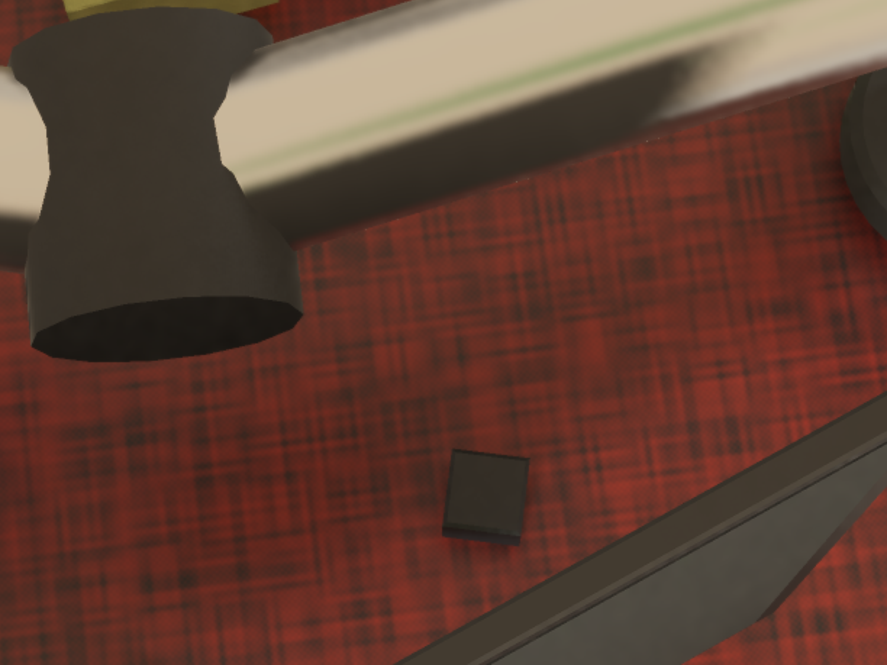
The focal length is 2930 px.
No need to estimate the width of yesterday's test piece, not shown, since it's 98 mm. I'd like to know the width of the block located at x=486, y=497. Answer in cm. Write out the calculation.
Depth ≈ 98.5 cm
Edge pixels: (446, 492), (524, 502)
Size in the image = √((524 − 446)² + (502 − 492)²) = 79 px
Actual size = depth × size in the image / focal length = 98.5 × 79 / 2930 = 2.7 cm
